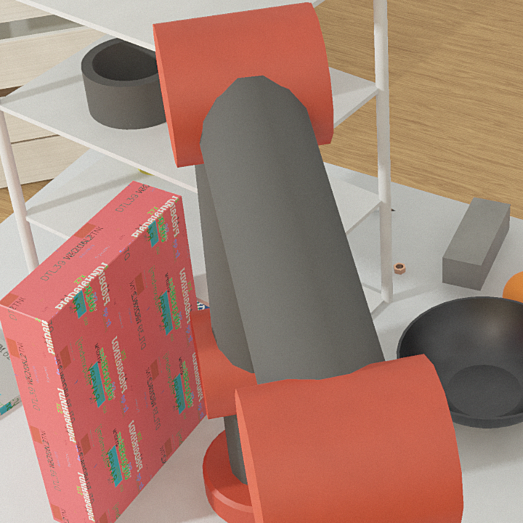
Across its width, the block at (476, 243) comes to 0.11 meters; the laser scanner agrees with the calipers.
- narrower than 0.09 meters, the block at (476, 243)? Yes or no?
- no
